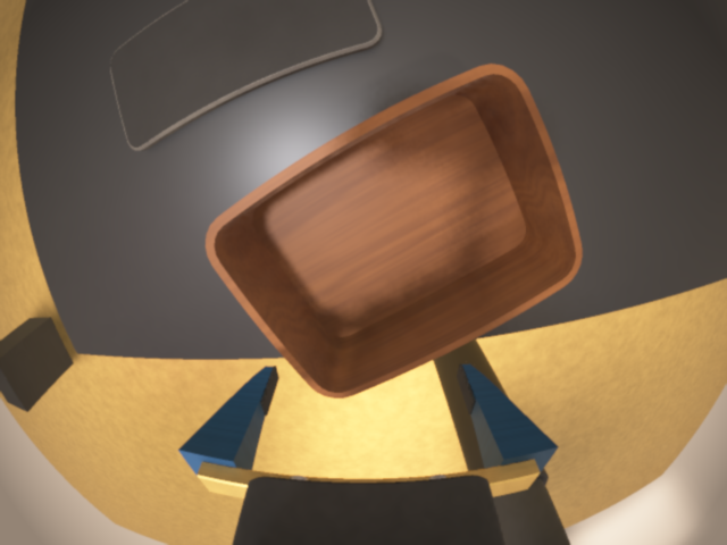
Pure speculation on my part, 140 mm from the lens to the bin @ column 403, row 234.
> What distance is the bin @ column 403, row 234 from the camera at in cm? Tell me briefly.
Relative to the camera, the bin @ column 403, row 234 sits at a depth of 16.3 centimeters.
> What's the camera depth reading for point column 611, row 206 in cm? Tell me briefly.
Point column 611, row 206 is at a depth of 15.9 centimeters.
